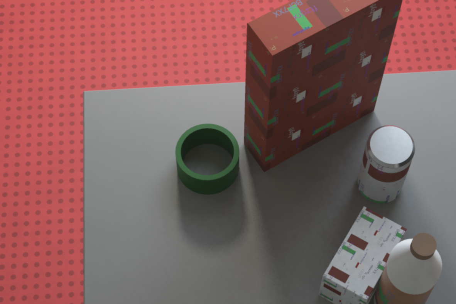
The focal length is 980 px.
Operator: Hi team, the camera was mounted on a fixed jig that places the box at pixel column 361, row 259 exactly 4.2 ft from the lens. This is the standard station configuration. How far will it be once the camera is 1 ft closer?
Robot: 3.2 ft
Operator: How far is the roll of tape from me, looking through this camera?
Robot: 4.7 ft
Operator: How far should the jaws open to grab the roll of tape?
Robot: 0.3 ft
